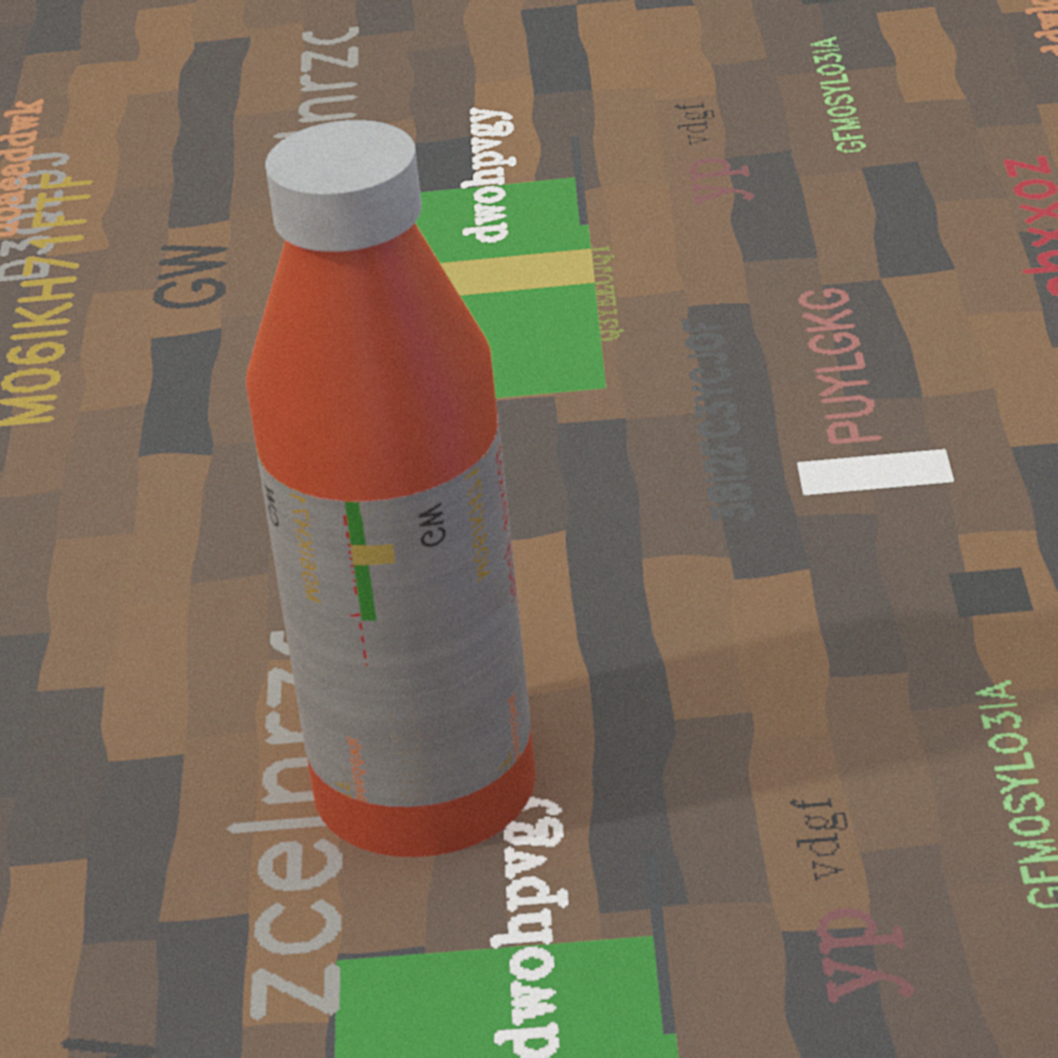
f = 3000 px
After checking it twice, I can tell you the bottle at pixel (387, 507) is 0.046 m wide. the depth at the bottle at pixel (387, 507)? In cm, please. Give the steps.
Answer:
Actual size = 4.6 cm (from the question)
Opposite edges: (265, 502), (503, 475)
Size in pixels = sqrt((503 - 265)^2 + (502 - 475)^2) = 240 px
Depth = focal length * actual size / size in pixels = 3000 * 4.6 / 240 = 57.5 cm
